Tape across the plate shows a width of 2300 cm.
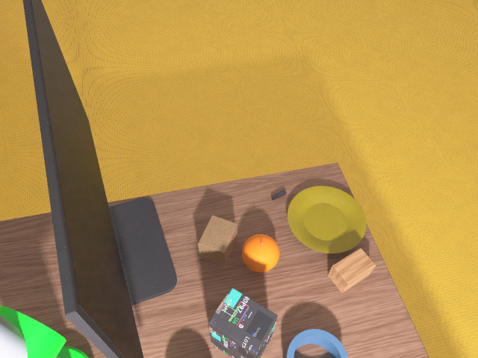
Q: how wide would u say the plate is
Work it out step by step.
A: 2300 cm can't be right, so I'll go by the picture.
Distance ~ 83.9 cm
Edge pixels: (291, 202), (362, 237)
Apparent size = sqrt((362 - 291)**2 + (237 - 202)**2) = 79 px
Focal length ~ 410 px
Real size = distance * apparent size / focal length = 83.9 * 79 / 410 = 16.2 cm
